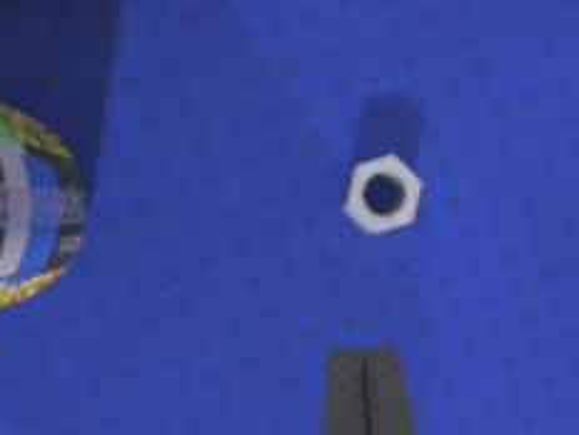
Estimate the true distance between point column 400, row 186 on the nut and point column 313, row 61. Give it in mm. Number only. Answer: 43
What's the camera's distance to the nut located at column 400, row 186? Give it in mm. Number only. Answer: 174
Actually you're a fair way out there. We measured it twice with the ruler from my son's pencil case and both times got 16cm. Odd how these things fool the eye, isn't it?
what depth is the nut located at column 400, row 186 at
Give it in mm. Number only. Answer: 160
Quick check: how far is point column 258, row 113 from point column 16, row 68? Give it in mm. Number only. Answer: 60
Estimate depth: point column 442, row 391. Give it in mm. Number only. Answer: 168
